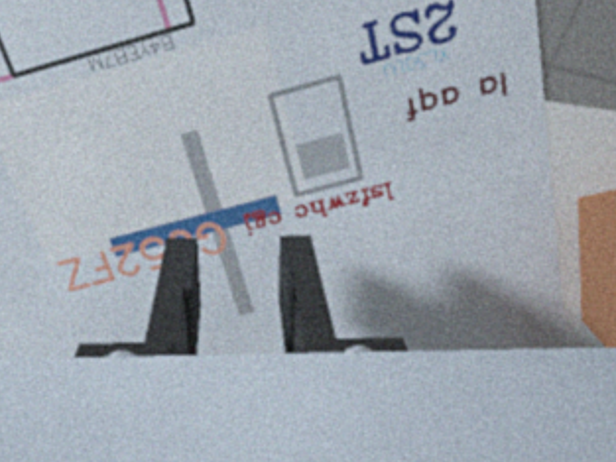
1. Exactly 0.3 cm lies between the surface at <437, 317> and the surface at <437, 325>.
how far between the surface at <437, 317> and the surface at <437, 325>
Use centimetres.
0.3
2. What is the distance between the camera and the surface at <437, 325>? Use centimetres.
22
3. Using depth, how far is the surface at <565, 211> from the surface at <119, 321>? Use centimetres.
14
